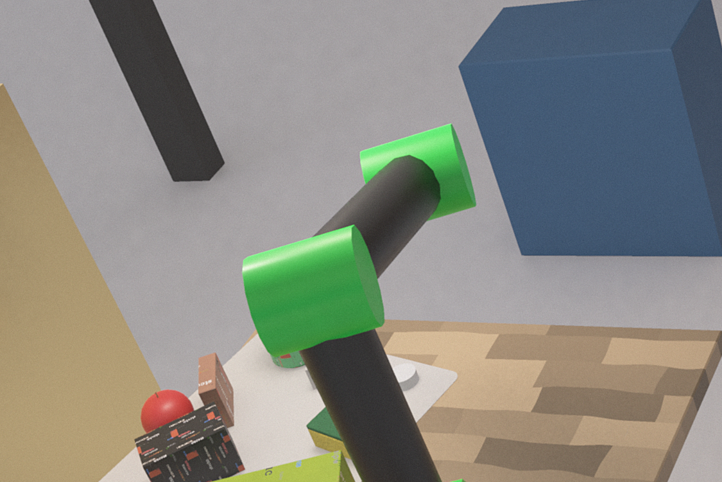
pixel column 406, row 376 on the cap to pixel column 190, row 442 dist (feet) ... 1
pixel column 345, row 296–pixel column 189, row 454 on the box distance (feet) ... 2
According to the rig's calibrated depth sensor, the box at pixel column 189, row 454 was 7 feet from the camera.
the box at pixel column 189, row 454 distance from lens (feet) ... 7
